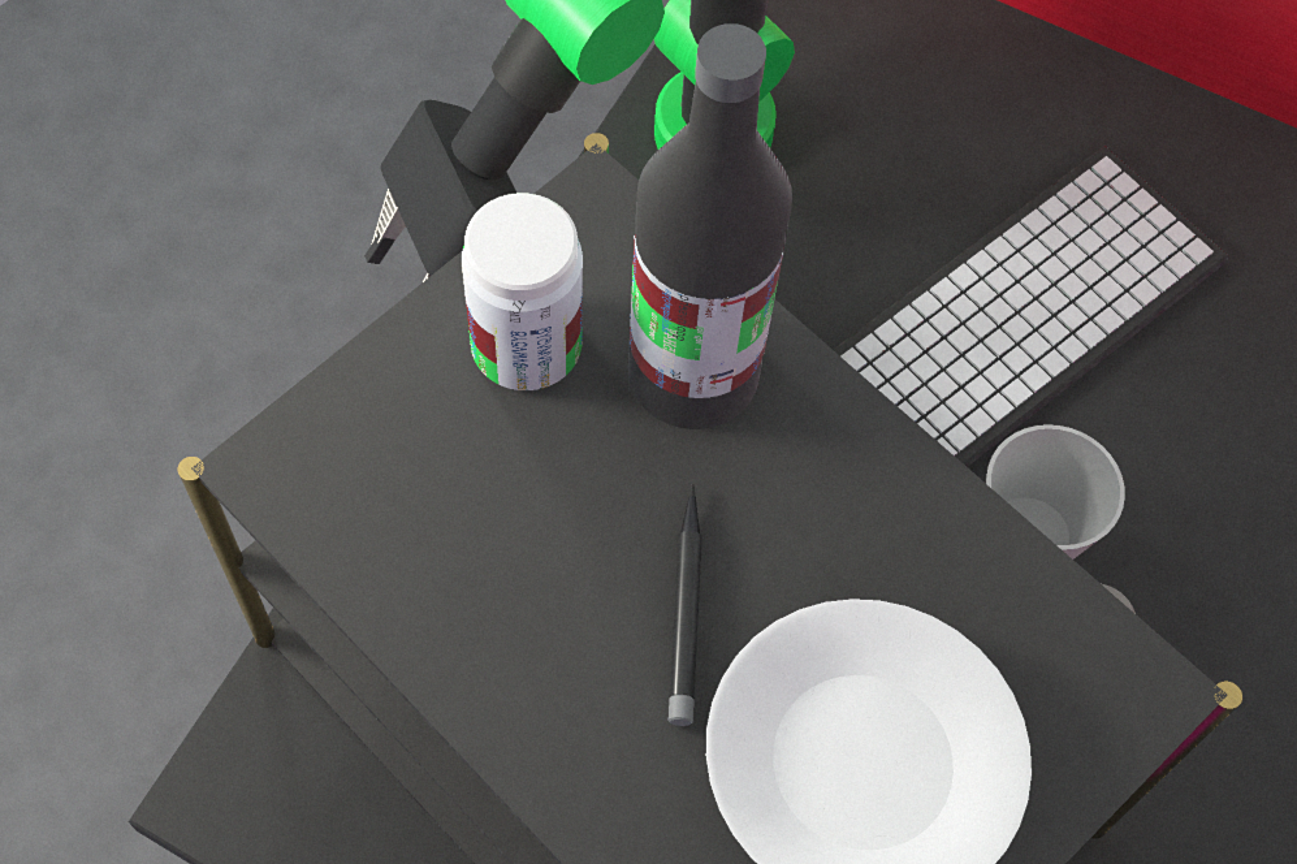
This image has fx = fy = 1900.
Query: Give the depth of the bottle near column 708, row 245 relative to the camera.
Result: ~910 millimetres
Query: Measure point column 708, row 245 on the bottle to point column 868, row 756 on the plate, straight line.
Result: ~288 millimetres
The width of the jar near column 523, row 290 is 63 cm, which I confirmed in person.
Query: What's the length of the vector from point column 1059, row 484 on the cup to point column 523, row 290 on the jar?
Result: ~529 millimetres
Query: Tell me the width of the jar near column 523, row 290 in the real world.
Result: 63 cm can't be right. It looks like about 63 millimetres.
